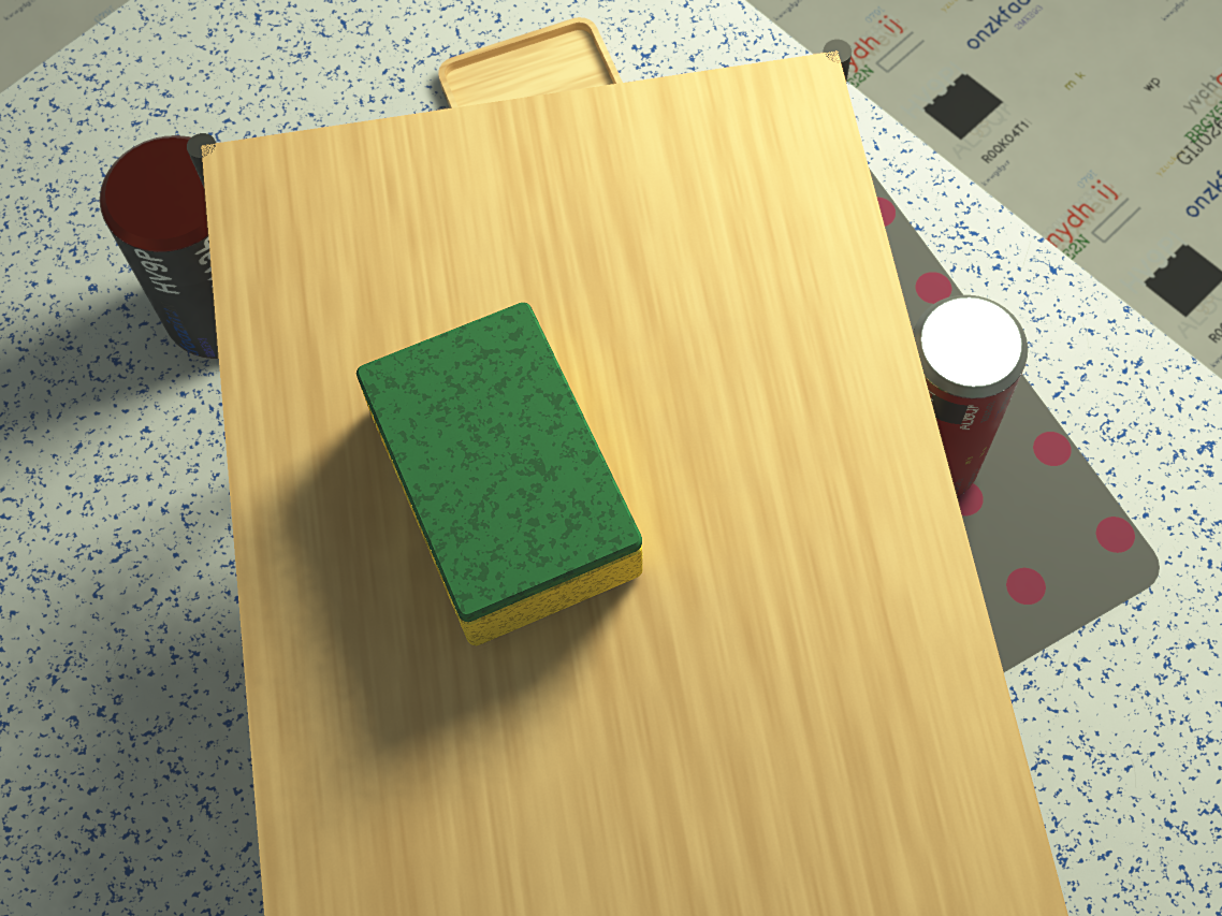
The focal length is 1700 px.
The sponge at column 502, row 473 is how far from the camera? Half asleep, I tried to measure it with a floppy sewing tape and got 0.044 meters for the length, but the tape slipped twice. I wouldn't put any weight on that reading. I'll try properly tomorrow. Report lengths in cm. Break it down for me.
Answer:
Actual size ≈ 10.3 cm
Edges: (445, 332), (563, 608)
Size in pixels = √((563 - 445)² + (608 - 332)²) = 300 px
Distance = focal length × actual size / size in pixels = 1700 × 10.3 / 300 = 58.4 cm
